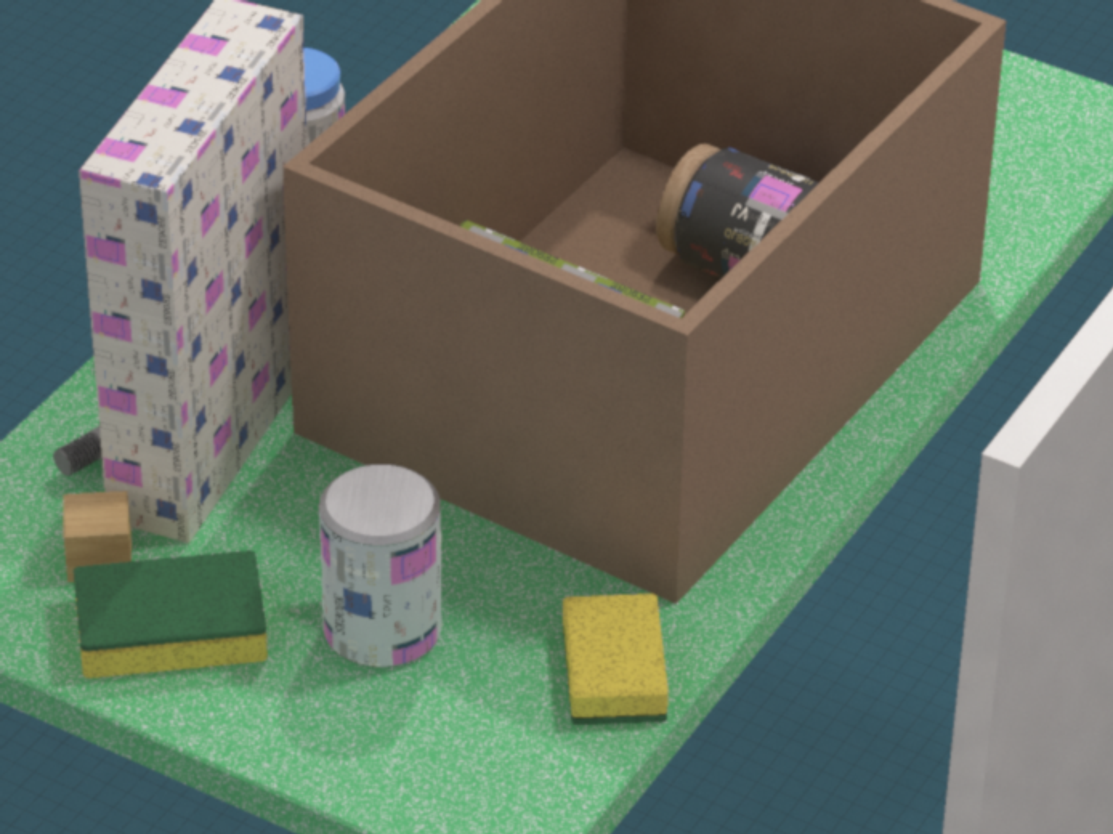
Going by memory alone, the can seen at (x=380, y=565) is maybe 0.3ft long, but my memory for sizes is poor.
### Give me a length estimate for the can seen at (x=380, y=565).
Roughly 0.4ft.

